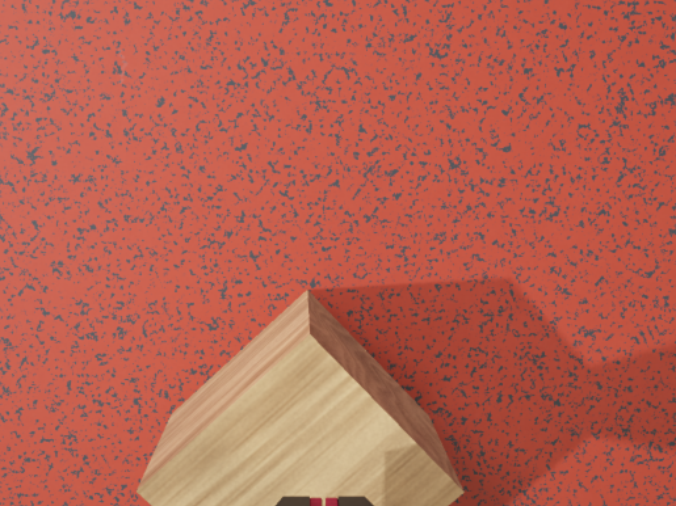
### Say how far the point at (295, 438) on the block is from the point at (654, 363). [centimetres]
10.8 centimetres

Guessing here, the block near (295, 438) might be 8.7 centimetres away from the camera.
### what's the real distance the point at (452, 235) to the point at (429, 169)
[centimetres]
1.9 centimetres

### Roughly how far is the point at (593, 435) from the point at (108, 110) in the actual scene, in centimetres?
16 centimetres

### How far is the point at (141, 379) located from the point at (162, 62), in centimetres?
8.4 centimetres

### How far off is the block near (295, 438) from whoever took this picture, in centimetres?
14.5 centimetres

